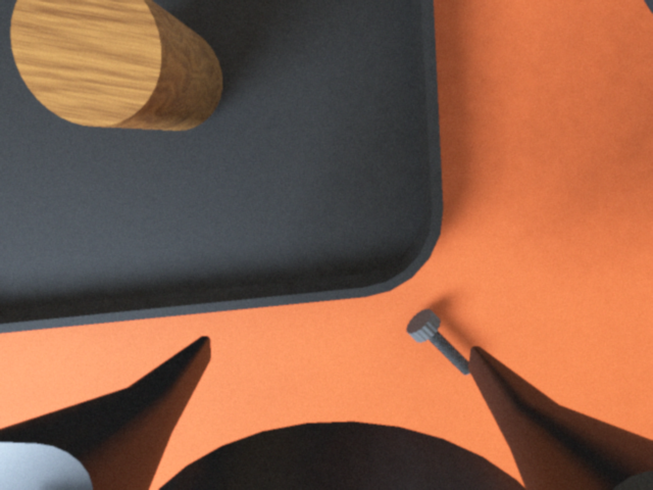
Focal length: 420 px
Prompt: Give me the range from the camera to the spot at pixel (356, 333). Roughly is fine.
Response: 19 cm.

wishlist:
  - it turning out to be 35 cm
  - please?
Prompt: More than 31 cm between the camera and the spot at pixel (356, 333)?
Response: Nope.

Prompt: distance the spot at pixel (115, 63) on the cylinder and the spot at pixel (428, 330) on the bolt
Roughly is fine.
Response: 14 cm.

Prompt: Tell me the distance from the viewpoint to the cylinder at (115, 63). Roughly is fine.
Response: 11 cm.

